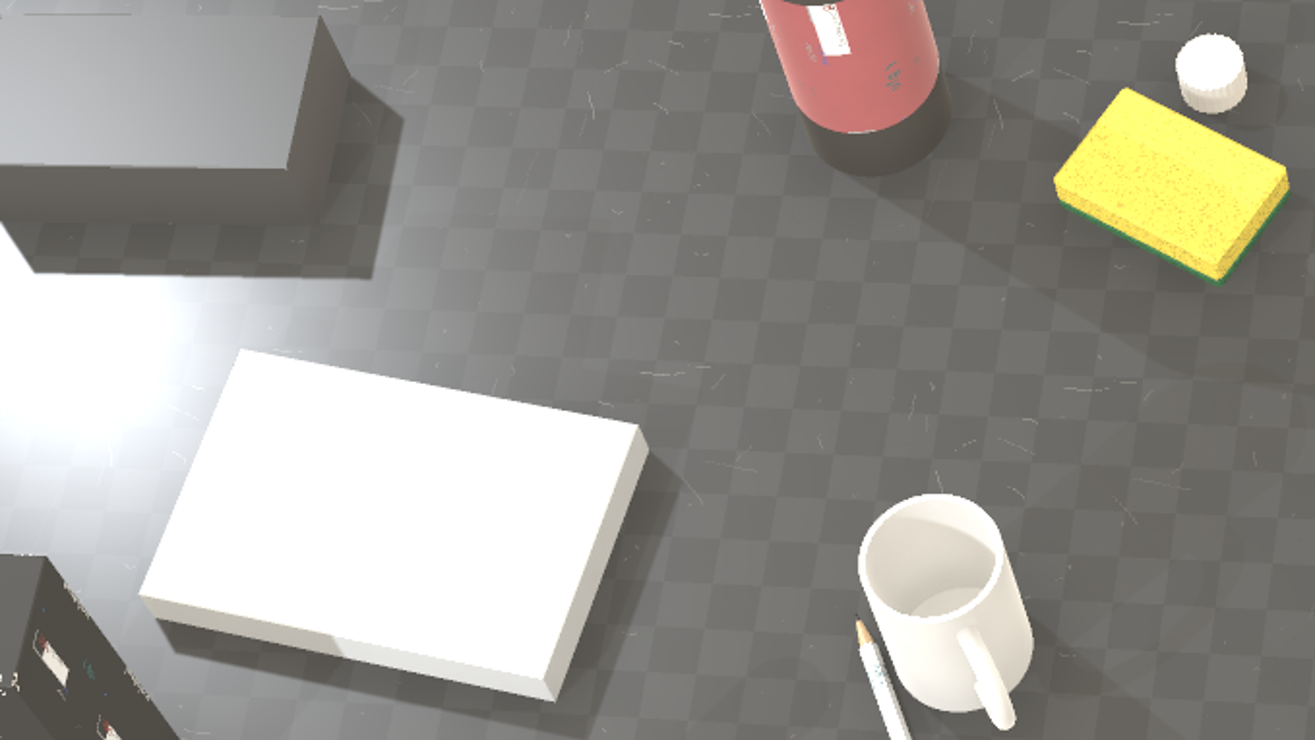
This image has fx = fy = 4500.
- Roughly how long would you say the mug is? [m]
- ~0.11 m.
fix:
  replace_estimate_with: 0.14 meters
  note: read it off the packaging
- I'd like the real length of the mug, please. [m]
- 0.14 m.
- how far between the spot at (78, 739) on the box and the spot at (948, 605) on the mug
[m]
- ~0.54 m.
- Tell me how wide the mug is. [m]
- ~0.09 m.
